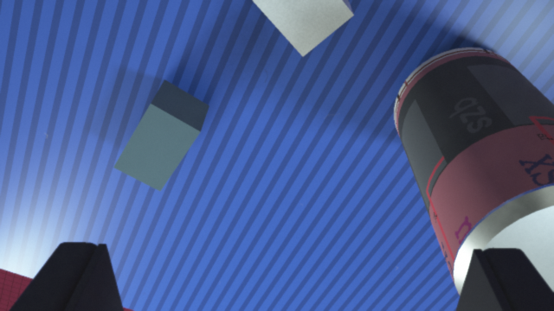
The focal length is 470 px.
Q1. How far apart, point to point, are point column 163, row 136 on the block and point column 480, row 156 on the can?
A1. Looks like 14.8 cm.

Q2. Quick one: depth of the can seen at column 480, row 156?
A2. Somewhere near 16.3 cm.

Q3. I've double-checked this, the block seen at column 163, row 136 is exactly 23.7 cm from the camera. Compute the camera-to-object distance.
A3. It's 23.7 cm away.

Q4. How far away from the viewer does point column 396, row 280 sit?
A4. Depth: 32.9 cm.

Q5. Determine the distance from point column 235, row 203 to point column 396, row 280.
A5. 12.8 cm

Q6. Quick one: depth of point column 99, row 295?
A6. The depth is 8.4 cm.

